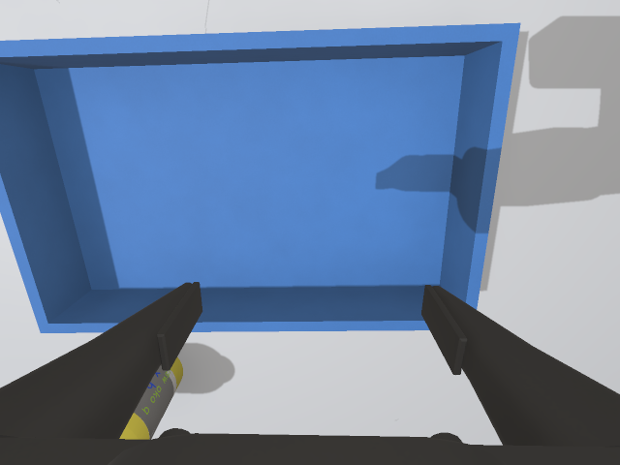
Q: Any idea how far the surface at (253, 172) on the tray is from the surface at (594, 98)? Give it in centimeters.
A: About 23cm.
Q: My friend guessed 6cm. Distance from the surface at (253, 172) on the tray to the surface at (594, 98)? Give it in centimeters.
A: About 23cm.
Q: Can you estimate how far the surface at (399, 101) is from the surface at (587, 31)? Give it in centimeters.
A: About 12cm.
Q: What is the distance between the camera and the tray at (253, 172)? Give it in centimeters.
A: About 24cm.
